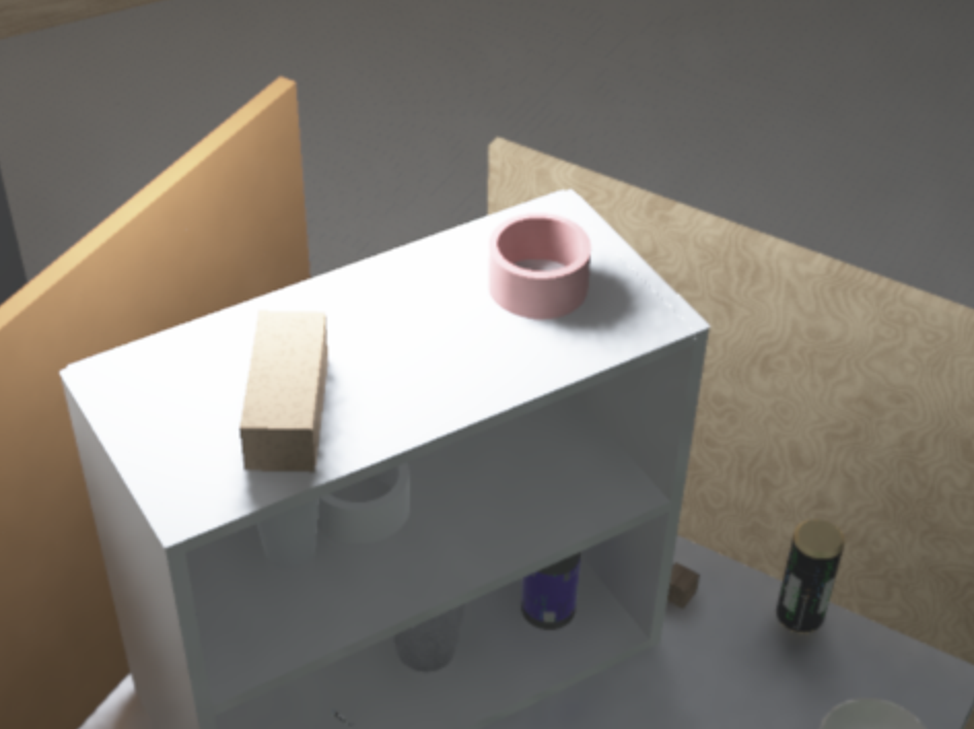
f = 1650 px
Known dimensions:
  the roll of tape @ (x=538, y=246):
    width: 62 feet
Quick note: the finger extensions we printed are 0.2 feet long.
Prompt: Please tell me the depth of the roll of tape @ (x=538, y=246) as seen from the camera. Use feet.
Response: 4.9 feet

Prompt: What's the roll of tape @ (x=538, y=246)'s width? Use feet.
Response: It looks closer to 0.3 feet, so I'd double-check that 62 feet.

